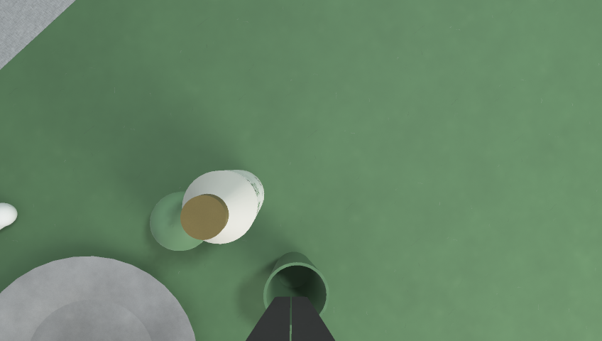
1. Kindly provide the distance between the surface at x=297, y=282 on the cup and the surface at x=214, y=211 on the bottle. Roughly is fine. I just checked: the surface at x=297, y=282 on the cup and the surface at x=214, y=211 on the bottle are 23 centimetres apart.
23 centimetres.
